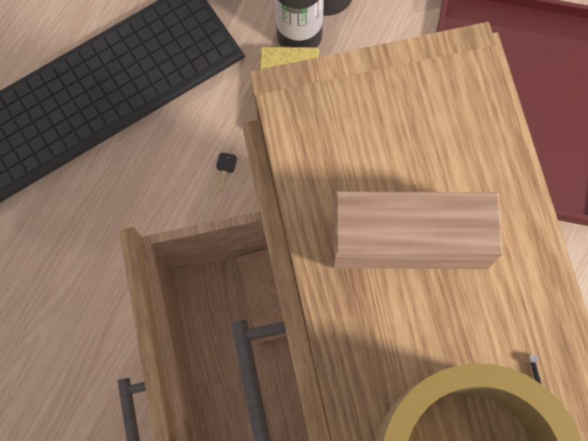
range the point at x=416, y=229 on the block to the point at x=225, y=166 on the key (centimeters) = 61.2
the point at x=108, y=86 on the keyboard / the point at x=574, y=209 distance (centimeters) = 60.4
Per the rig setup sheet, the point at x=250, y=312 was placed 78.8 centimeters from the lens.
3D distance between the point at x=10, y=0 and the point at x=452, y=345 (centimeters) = 87.3
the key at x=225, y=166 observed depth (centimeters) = 102
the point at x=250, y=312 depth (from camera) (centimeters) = 78.8
